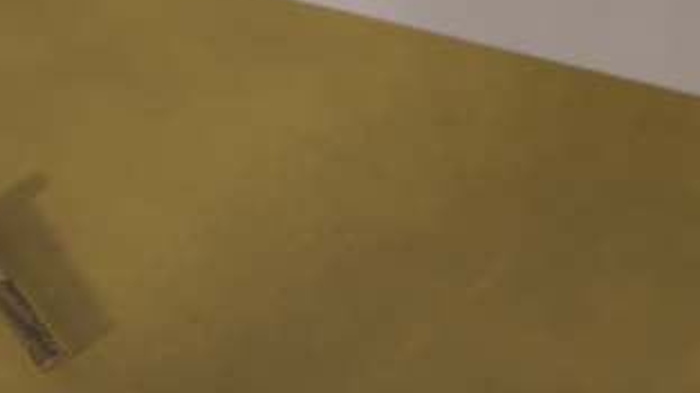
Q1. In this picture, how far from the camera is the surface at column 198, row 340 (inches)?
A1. 13.4

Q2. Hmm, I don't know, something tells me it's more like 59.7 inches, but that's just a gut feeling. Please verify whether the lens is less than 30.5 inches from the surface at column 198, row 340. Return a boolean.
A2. True

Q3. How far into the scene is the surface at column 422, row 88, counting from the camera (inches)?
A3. 15.3

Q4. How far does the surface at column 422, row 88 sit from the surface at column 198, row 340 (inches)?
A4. 5.3

